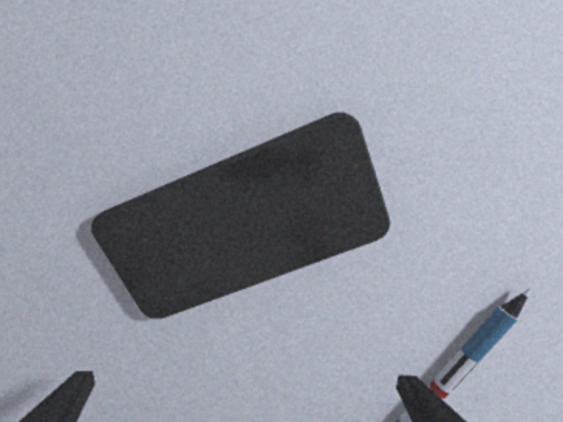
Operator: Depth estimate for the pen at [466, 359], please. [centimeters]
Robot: 23cm
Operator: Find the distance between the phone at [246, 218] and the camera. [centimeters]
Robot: 18cm
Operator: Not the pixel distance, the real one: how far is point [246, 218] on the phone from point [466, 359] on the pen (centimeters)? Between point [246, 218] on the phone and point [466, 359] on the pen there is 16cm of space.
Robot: 16cm
